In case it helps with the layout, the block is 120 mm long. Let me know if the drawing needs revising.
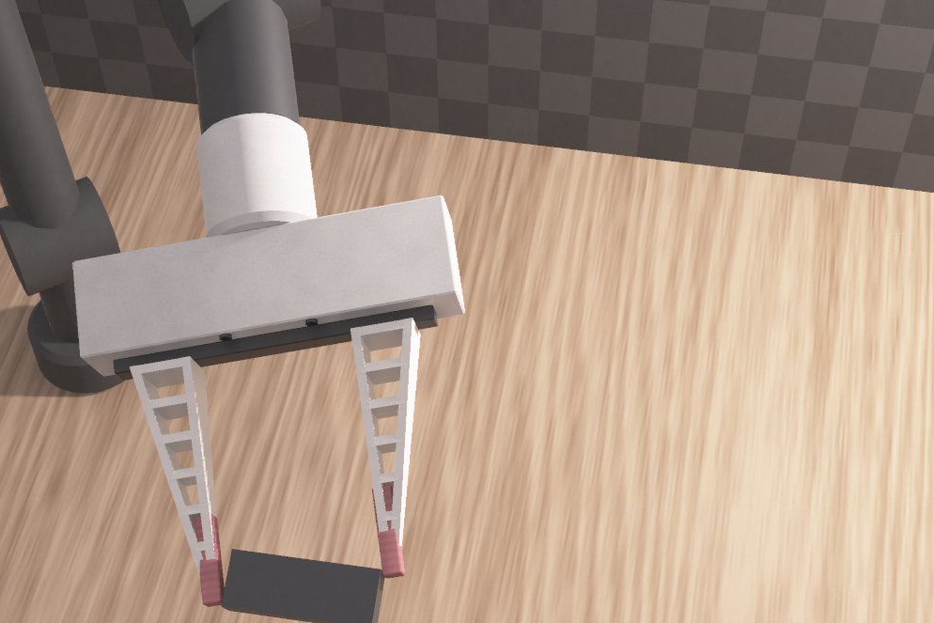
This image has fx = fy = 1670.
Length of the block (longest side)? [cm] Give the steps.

Physical span ≈ 12.0 cm (your figure)
Answer: 12.0 cm
